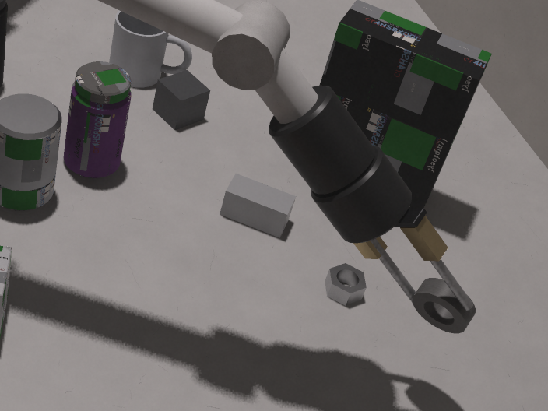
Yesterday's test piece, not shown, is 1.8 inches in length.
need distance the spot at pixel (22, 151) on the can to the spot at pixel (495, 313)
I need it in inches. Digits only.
21.4
